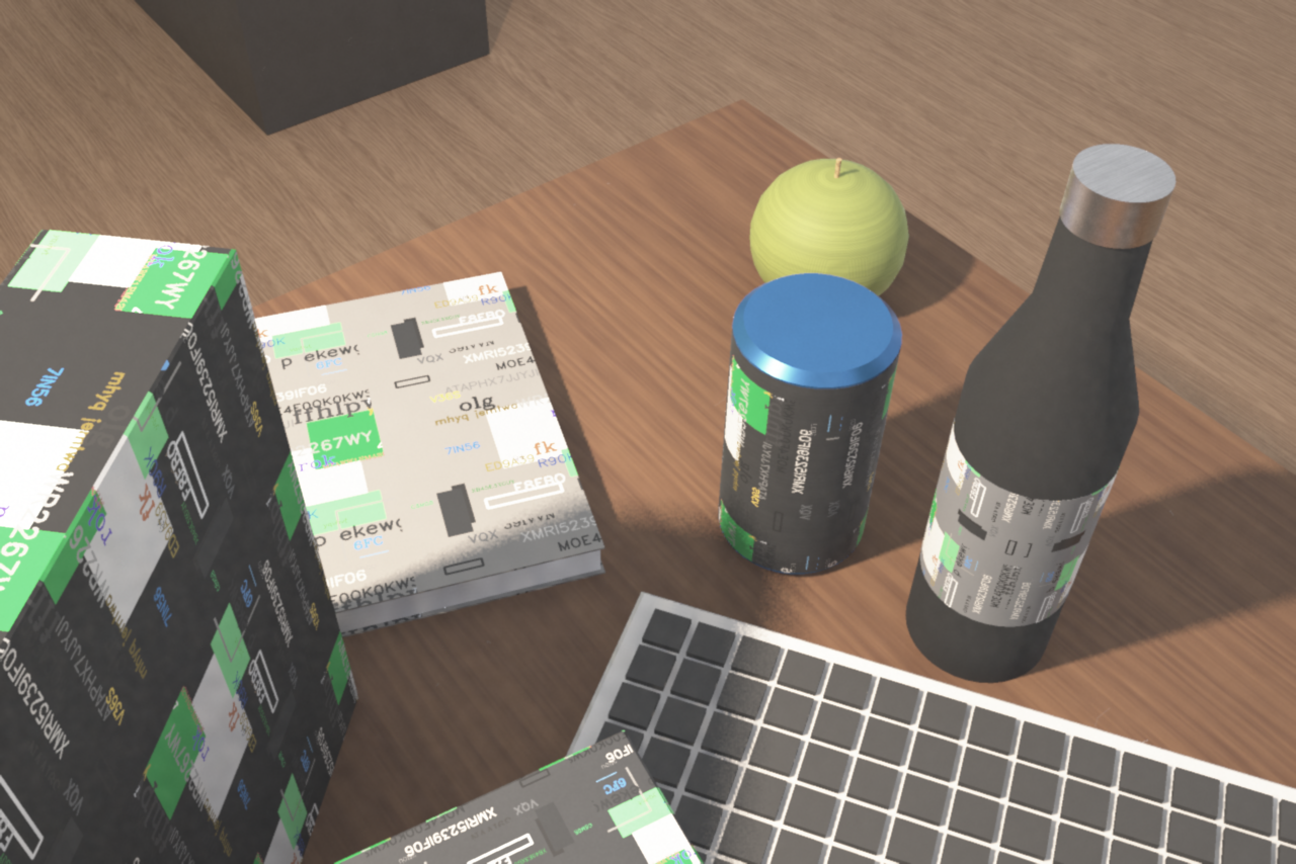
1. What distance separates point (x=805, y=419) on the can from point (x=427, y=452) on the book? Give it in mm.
189
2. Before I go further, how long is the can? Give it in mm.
132
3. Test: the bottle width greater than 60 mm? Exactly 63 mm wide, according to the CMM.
yes
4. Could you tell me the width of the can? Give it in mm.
68
